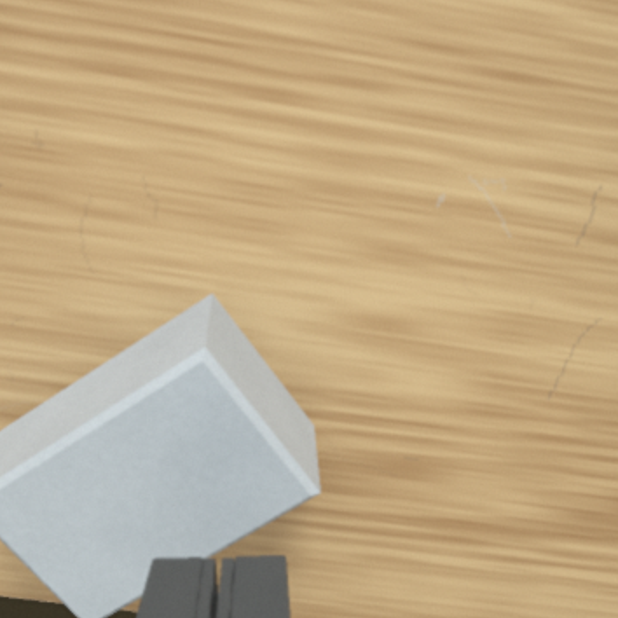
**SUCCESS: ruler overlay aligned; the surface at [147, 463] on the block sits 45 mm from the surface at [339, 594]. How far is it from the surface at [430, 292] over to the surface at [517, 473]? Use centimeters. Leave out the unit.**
3

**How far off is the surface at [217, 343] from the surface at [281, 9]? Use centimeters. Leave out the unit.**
3.8

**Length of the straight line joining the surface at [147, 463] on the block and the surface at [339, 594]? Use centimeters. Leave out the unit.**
4.5

